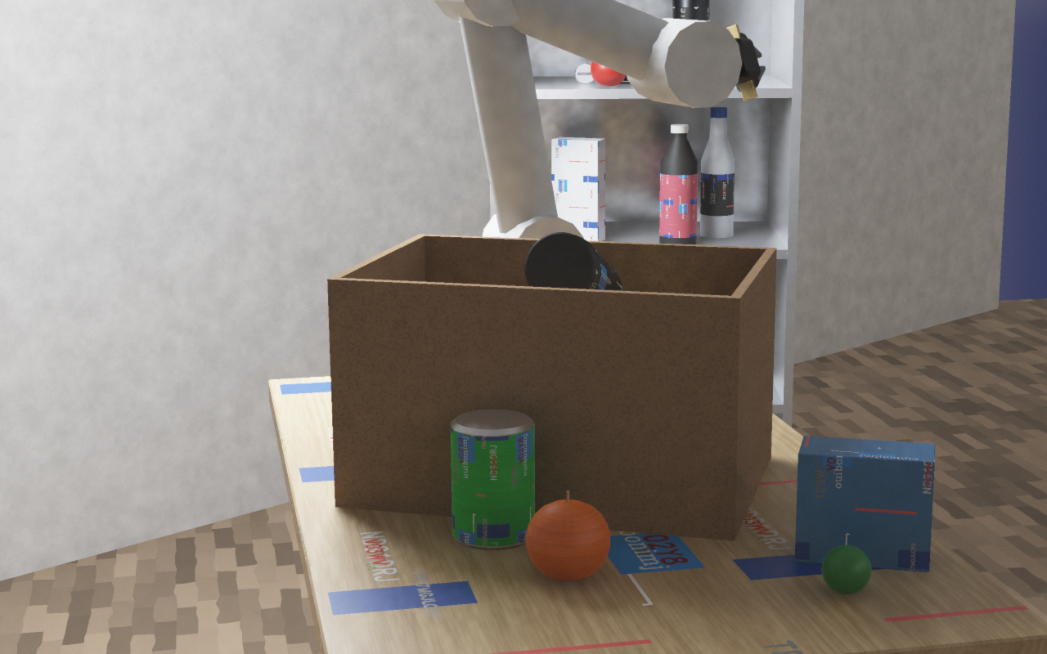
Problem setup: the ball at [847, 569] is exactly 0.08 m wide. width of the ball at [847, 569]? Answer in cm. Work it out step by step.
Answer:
Real size ~ 8.0 cm (as stated)
Answer: 8.0 cm
